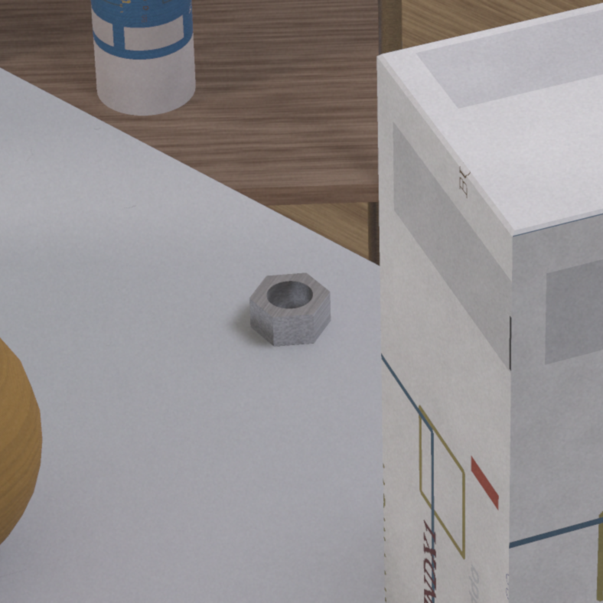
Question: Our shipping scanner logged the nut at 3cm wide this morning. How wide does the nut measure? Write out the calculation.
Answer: Physical size ≈ 3.0 cm (from the question)
So the width is 3.0 cm.
